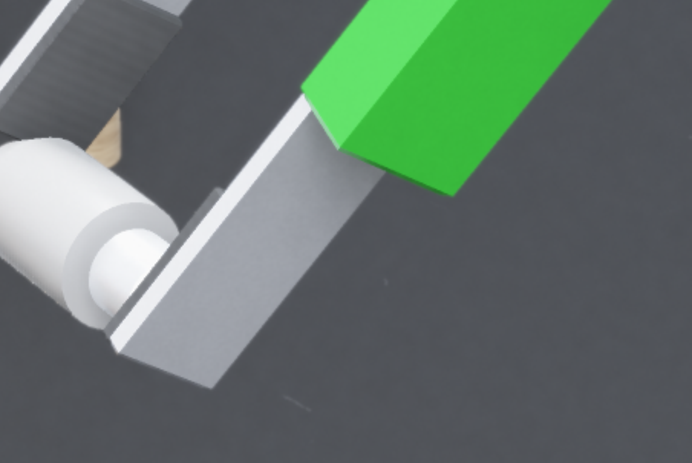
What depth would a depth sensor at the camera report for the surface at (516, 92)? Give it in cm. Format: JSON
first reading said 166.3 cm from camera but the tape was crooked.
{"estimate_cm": 74.5}
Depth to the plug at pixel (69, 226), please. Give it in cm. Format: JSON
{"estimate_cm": 77.7}
